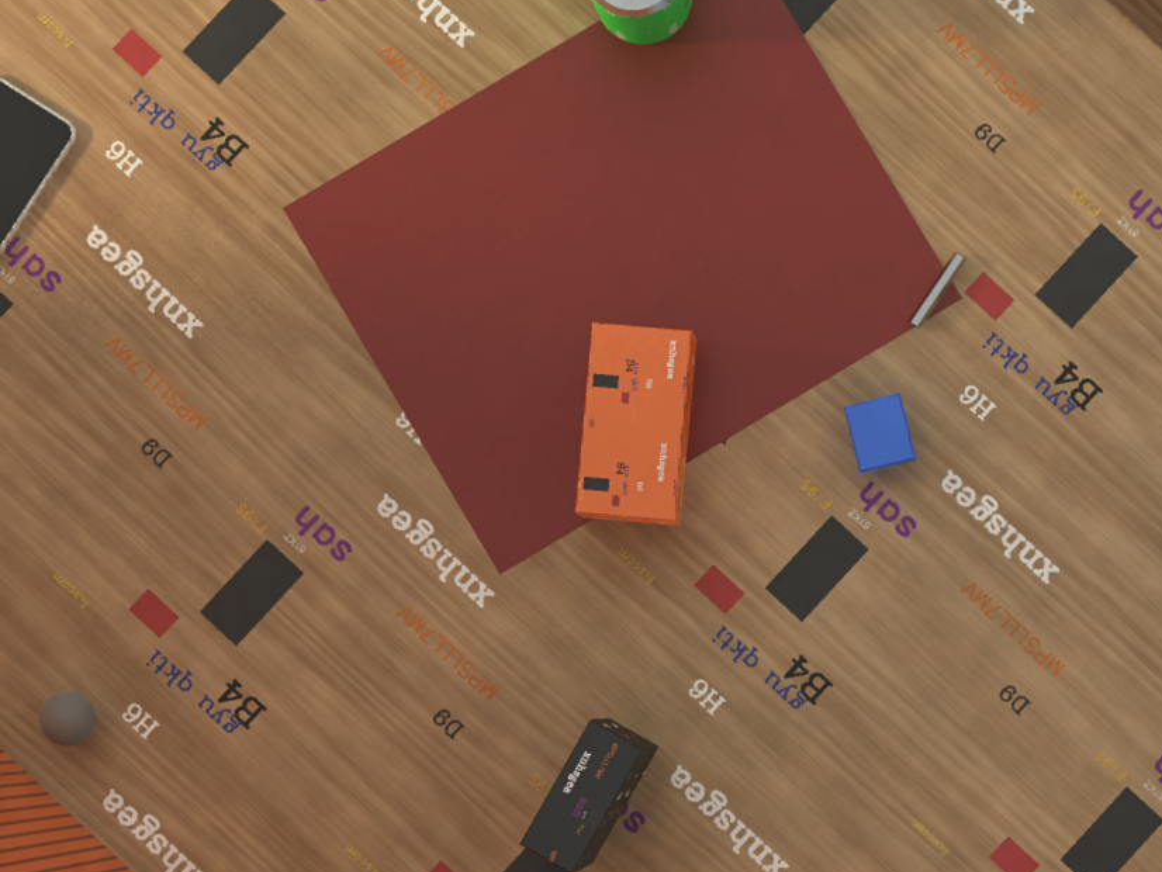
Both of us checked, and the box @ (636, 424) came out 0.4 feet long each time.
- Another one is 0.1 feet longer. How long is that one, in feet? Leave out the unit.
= 0.5
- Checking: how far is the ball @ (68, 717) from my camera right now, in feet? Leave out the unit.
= 8.9
